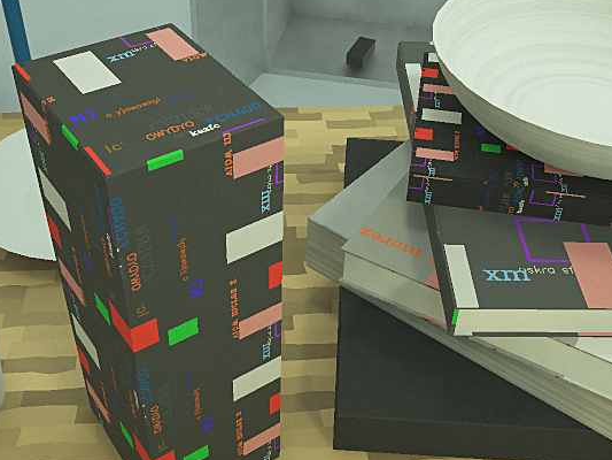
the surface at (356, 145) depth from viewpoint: 567 mm
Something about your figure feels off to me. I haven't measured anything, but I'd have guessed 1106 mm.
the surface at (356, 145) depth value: 567 mm
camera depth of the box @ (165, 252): 281 mm
